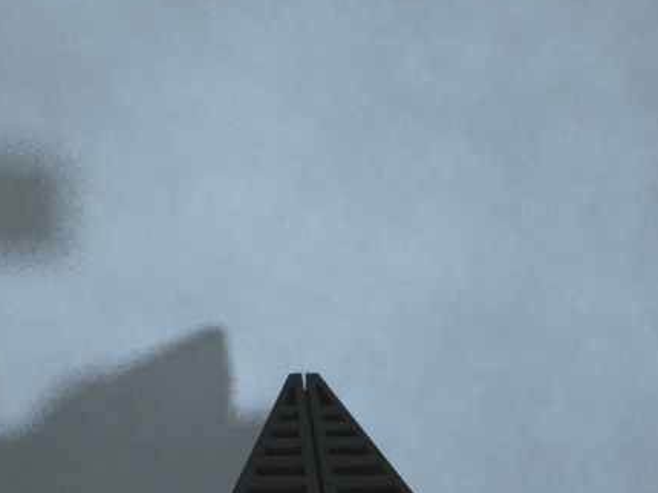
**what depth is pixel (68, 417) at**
about 178mm

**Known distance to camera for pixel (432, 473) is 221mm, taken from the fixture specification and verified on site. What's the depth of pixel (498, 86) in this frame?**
about 251mm

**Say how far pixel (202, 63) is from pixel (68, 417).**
about 132mm

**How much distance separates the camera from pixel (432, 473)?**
221mm

